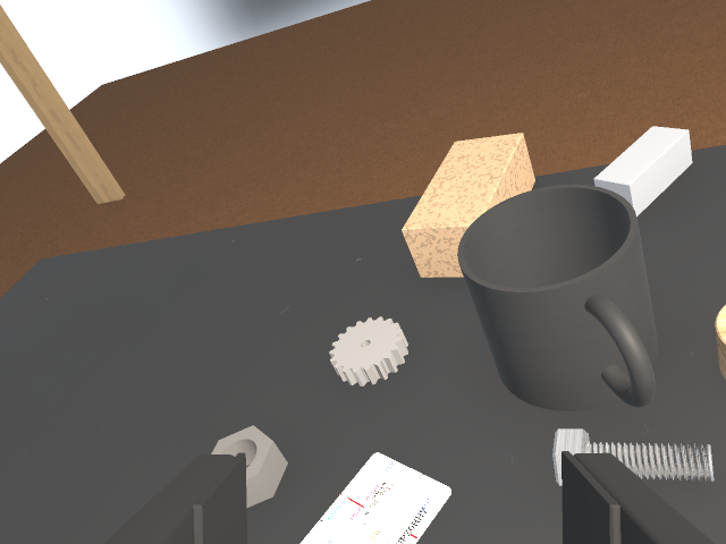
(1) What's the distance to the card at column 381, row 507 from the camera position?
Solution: 0.34 m
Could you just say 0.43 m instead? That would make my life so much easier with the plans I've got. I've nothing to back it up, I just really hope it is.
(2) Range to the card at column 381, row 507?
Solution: 0.34 m
